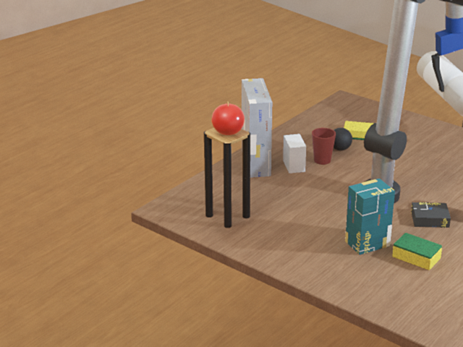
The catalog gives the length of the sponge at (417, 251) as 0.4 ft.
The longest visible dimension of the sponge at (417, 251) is 0.4 ft.
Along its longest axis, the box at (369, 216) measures 0.6 ft.
